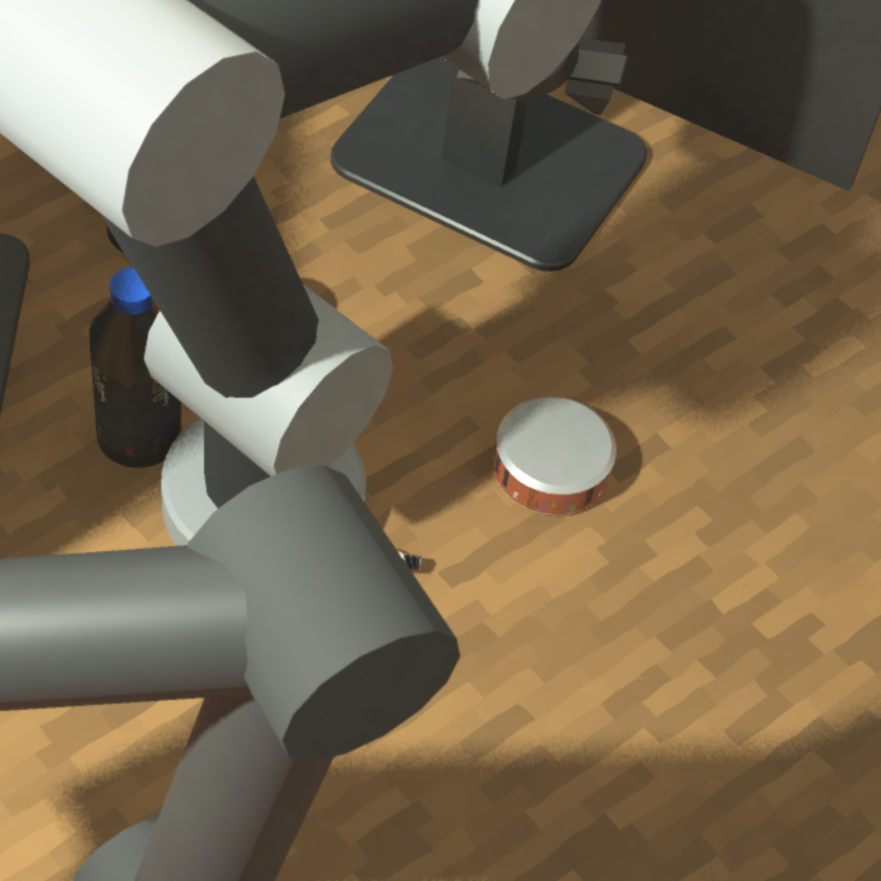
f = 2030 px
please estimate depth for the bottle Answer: About 138 centimeters from the camera.
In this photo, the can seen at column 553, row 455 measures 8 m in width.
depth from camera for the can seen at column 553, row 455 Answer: Looks like 143 centimeters.
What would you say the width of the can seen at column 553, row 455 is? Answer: 8 m can't be right. It looks like about 8 centimeters.
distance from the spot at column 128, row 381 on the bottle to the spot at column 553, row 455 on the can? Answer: It comes to 31 centimeters.
